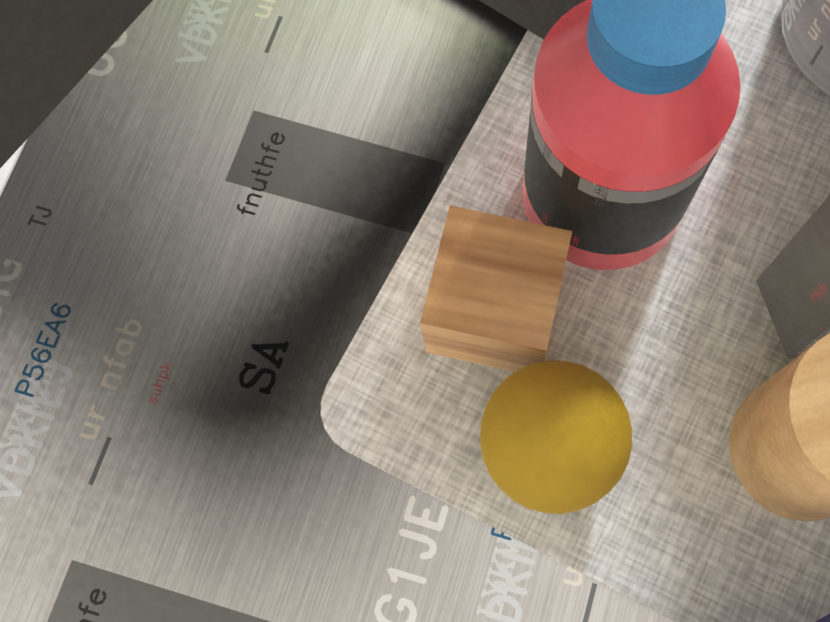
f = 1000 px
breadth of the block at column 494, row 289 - 3.6 cm.
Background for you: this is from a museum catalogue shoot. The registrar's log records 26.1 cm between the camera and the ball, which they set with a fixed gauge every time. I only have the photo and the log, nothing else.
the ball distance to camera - 26.1 cm.
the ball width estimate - 4.1 cm.
